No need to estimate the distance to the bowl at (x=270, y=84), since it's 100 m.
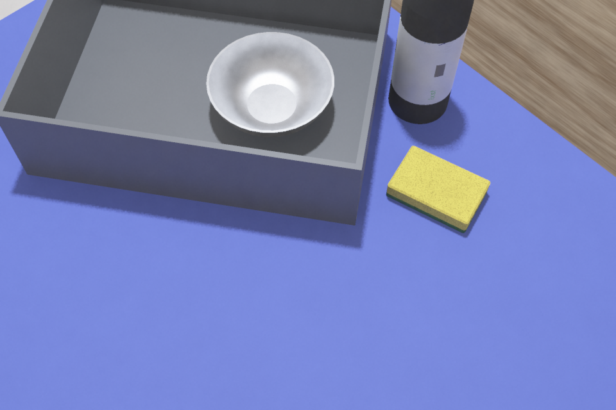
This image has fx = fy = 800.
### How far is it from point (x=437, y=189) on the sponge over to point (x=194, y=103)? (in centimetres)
32.8 centimeters

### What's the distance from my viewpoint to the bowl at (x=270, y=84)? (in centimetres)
I think there's been a mix-up: it looks like 103 centimeters, not 100 m.

